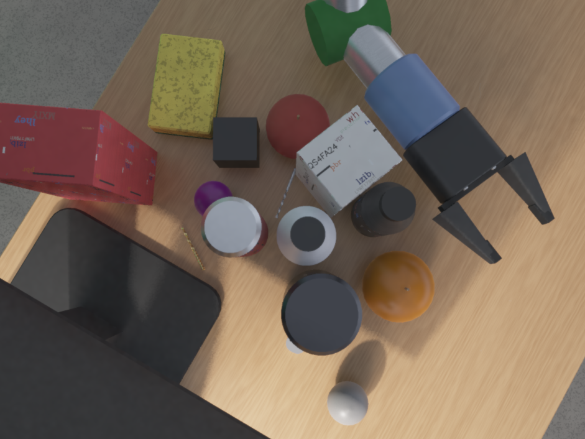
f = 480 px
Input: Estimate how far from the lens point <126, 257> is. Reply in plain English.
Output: Approximately 21 in.
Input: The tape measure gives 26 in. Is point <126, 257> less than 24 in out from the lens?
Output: no
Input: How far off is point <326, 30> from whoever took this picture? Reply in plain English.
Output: That's 22 in.
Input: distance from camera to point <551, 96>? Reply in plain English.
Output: The camera is 27 in from point <551, 96>.
